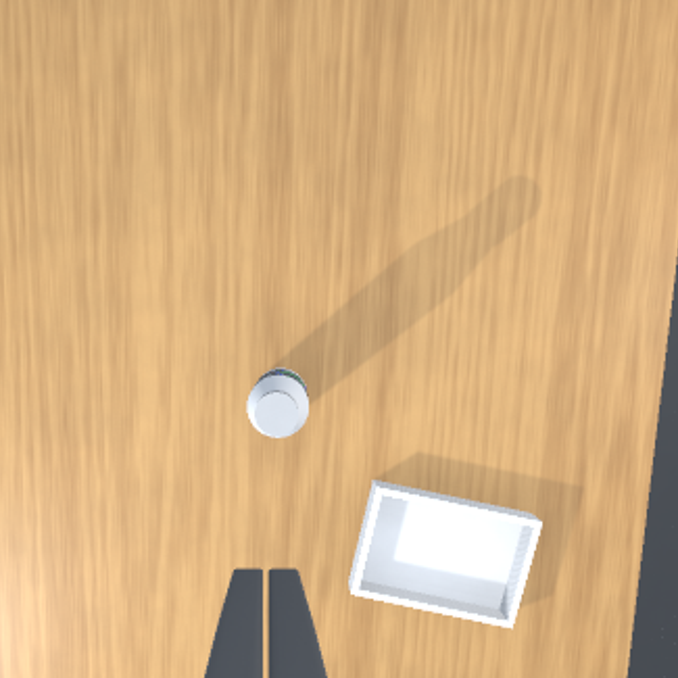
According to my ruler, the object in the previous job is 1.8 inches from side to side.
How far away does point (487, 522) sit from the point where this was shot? about 21.6 inches
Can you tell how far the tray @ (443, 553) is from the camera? about 21.5 inches
